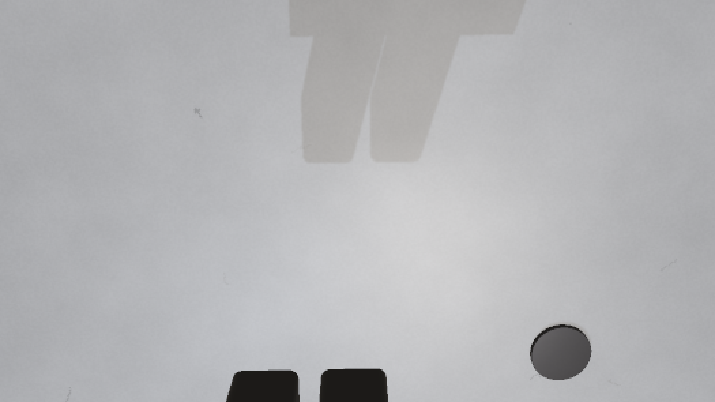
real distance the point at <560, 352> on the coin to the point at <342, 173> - 9.2 centimeters
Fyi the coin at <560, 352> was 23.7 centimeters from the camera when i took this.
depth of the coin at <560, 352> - 23.7 centimeters
